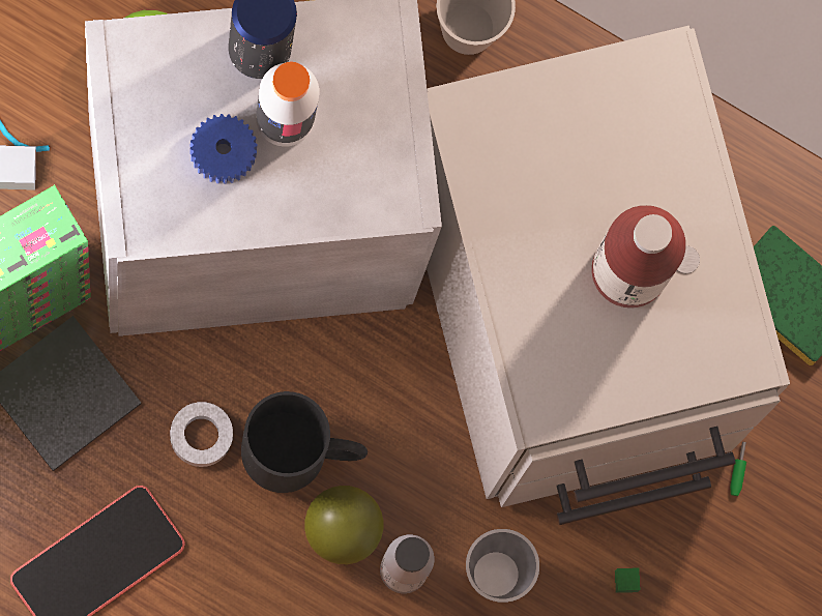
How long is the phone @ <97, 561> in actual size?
approximately 0.15 m
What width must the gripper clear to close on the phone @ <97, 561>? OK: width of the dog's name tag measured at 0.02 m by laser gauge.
approximately 0.07 m
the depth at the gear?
approximately 3.72 m
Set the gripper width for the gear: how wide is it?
approximately 0.06 m
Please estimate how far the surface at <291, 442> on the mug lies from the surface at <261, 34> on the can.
approximately 0.58 m
